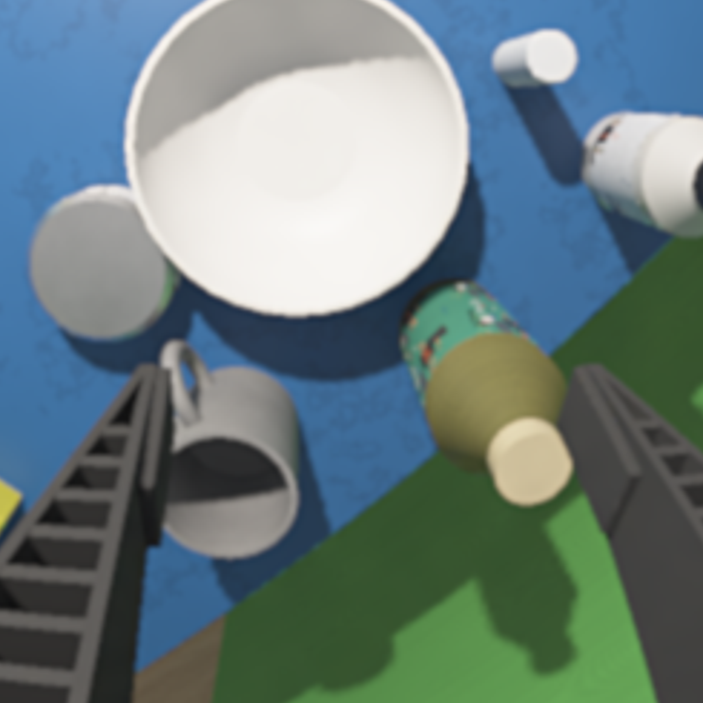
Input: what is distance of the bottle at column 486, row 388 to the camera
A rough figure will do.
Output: 30 centimetres
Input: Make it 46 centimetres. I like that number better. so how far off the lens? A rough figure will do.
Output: 30 centimetres
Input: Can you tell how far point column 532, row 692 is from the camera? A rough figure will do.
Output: 64 centimetres
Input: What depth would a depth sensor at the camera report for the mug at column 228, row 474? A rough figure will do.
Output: 46 centimetres
